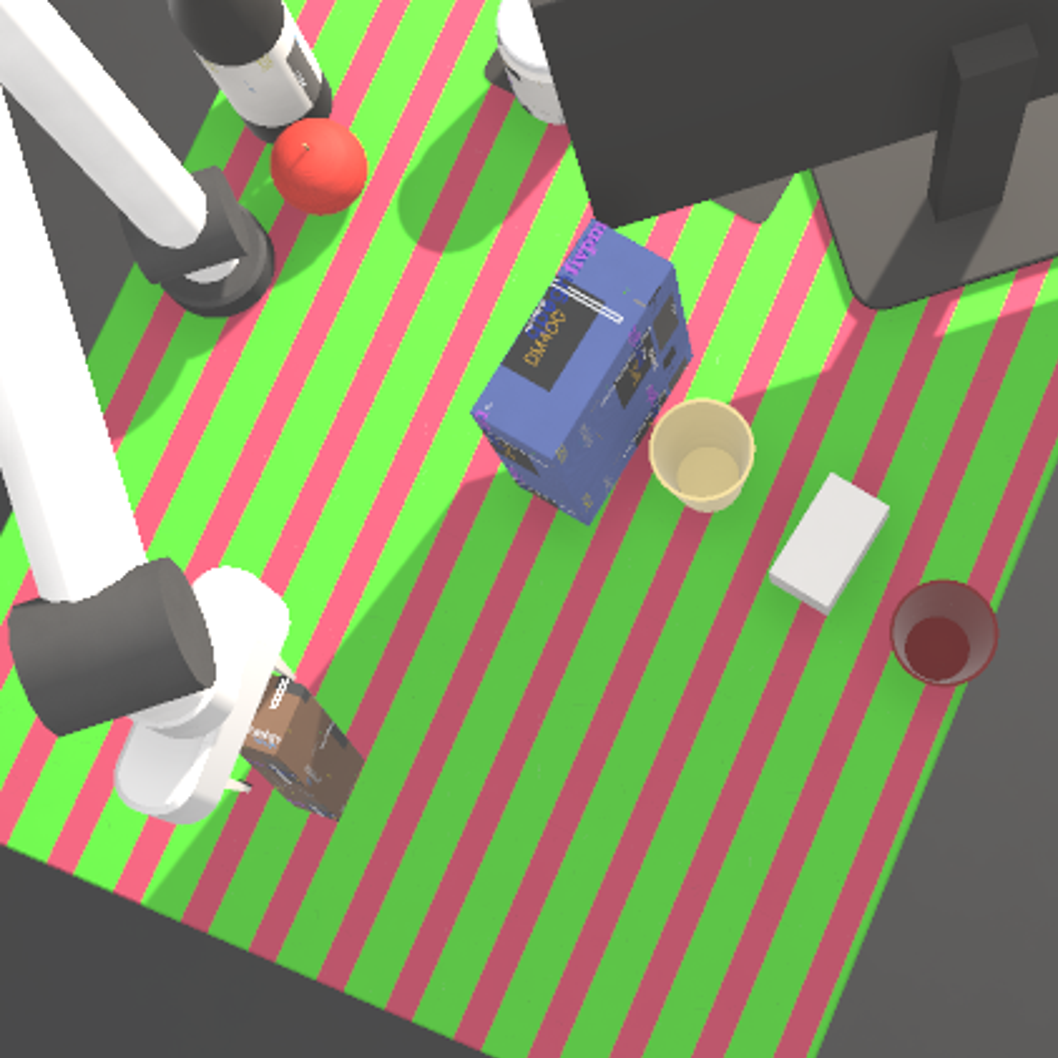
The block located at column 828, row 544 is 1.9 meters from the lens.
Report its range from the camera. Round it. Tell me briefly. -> 1.9 meters.
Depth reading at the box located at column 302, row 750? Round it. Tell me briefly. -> 1.6 meters.
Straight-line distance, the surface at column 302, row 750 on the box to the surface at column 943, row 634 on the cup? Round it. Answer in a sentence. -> I get 0.6 meters.
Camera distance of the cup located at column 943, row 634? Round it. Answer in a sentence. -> It's 1.9 meters away.
